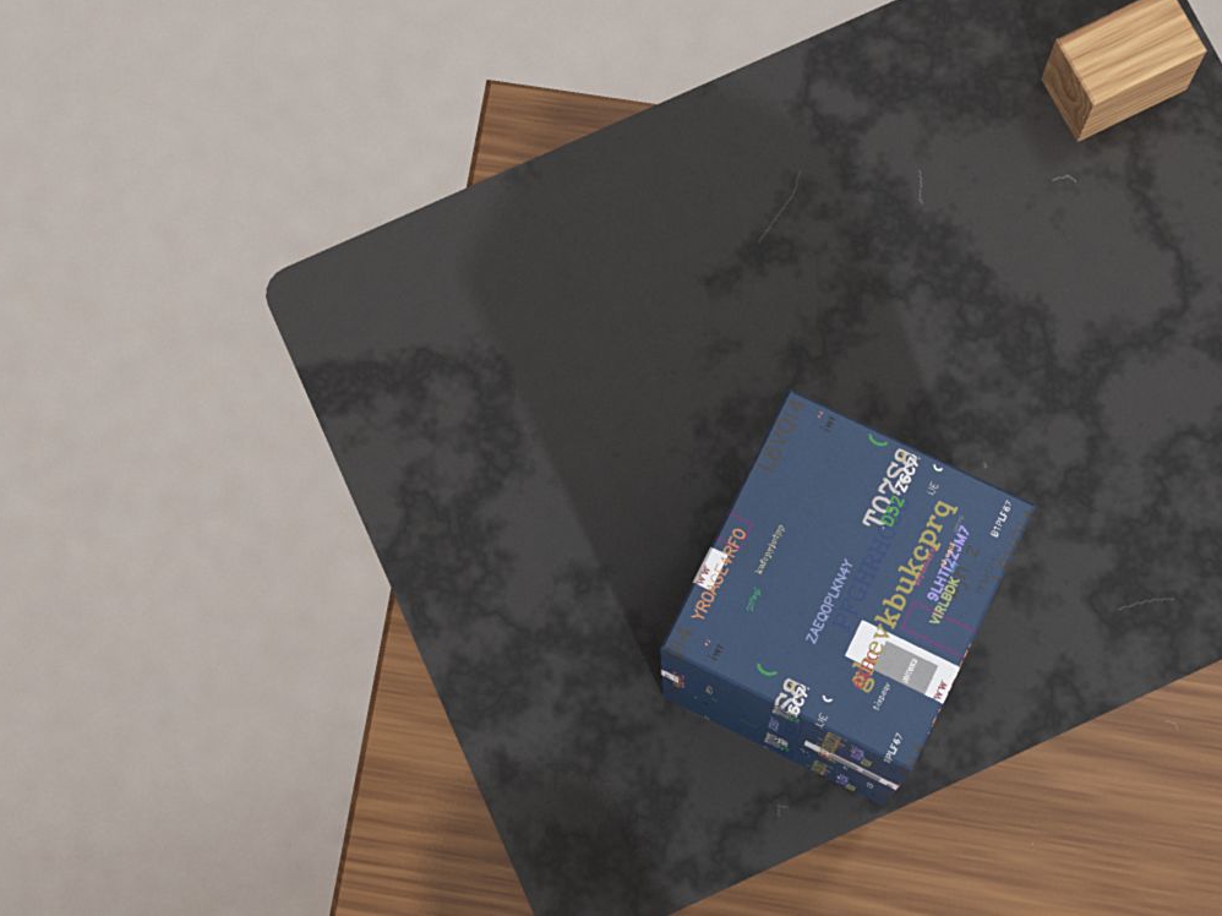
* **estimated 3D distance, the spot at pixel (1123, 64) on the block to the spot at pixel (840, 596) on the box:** 20.5 centimetres
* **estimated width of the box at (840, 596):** 7.1 centimetres
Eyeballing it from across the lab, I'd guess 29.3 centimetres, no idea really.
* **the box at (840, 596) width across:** 7.1 centimetres
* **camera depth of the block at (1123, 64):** 77.7 centimetres
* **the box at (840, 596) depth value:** 67.5 centimetres
